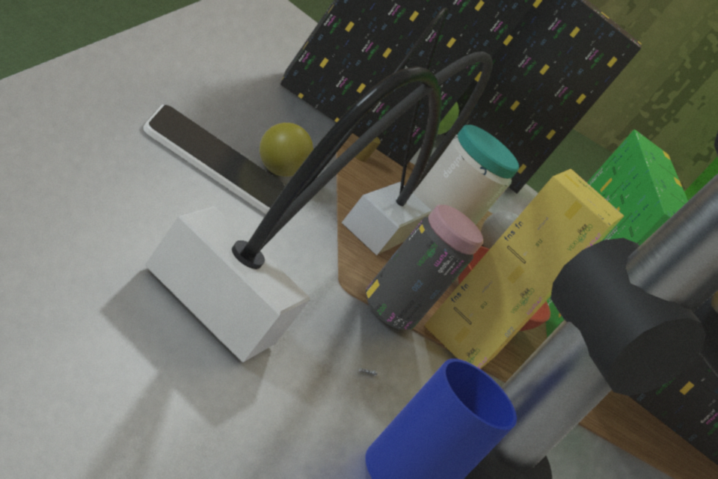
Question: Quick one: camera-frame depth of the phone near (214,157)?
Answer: 1.05 meters

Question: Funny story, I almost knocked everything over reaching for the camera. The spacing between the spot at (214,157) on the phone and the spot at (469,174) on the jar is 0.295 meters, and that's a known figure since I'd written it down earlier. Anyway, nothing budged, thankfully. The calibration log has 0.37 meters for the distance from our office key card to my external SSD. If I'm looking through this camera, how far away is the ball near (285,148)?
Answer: 1.09 meters

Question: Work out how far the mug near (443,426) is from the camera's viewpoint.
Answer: 0.776 meters

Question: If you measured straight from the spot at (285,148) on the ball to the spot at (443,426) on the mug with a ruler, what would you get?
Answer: 0.413 meters

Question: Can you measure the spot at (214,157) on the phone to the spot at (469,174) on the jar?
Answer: 0.295 meters

